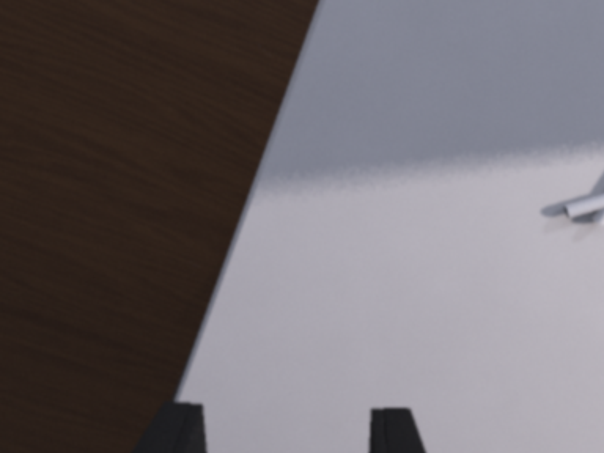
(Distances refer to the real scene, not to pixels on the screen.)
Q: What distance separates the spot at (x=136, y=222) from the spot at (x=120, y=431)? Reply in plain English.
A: Just about 46.8 cm.
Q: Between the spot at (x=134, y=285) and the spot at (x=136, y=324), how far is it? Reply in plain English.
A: My estimate is 8.3 cm.
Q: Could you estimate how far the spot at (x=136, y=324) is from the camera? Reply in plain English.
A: The spot at (x=136, y=324) sits about 112.7 cm away.
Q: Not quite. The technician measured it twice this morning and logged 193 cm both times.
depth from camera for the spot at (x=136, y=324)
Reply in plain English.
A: 193 cm from the camera.
